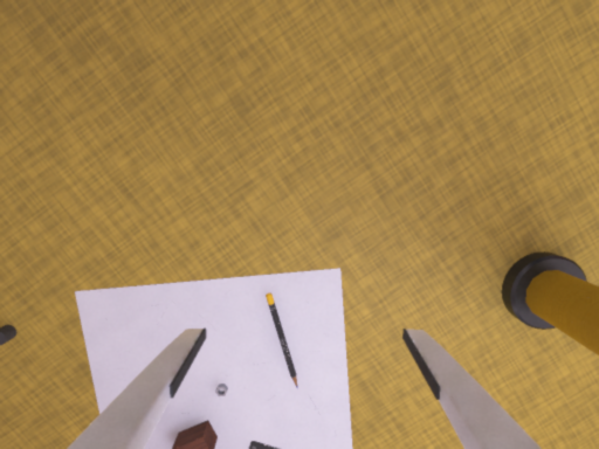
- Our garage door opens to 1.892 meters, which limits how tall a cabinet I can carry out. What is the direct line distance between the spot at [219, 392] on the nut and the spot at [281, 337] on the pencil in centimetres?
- About 10.7 cm
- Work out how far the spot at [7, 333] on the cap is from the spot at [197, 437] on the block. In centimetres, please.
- About 25.1 cm
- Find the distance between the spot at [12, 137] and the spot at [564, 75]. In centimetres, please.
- About 60.4 cm
